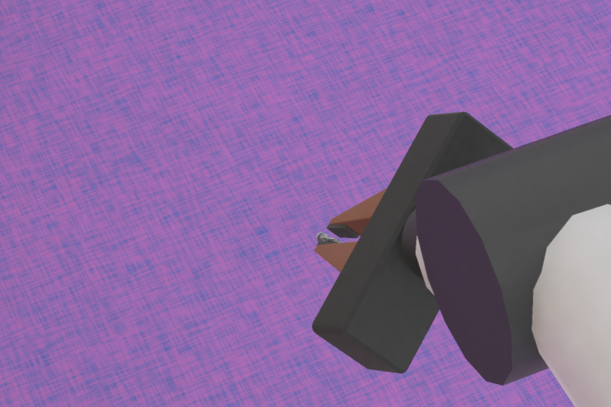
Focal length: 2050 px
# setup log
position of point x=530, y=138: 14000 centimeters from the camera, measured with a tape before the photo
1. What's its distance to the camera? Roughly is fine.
It looks closer to 235 centimeters, so I'd double-check that 14000 centimeters.
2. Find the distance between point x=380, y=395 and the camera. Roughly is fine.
Approx. 215 centimeters.
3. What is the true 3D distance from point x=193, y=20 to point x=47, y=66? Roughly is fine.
Approx. 18 centimeters.
